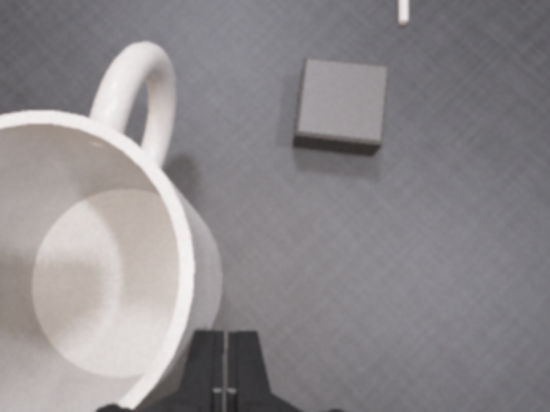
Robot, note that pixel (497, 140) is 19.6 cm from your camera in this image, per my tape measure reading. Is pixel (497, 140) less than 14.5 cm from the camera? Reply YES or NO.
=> NO
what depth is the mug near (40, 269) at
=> 18 cm
